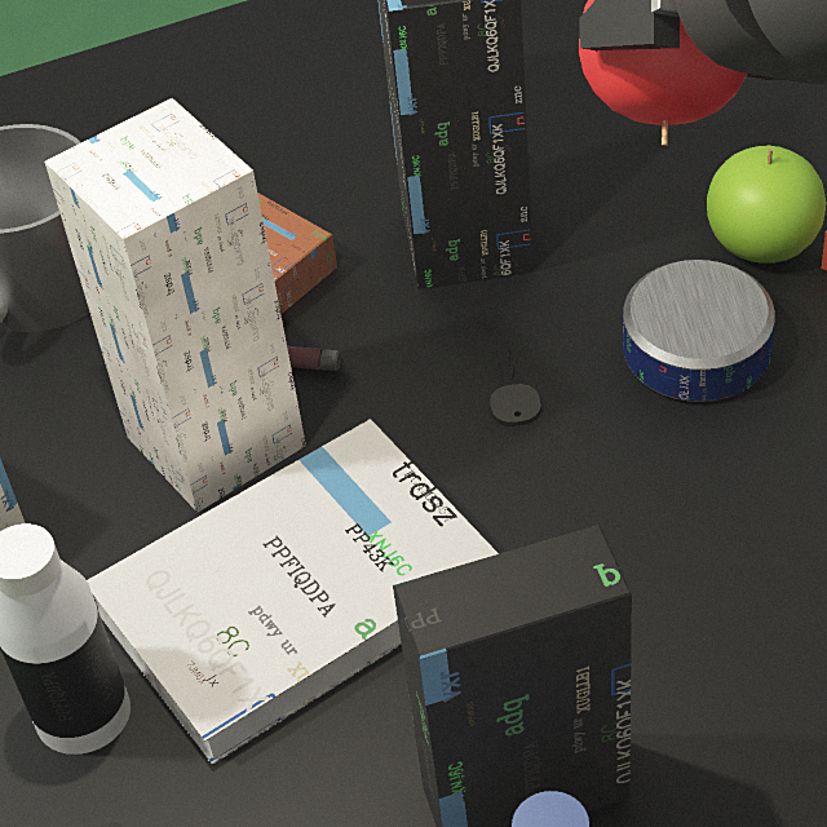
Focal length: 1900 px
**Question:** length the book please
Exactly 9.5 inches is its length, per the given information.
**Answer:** 9.5 inches

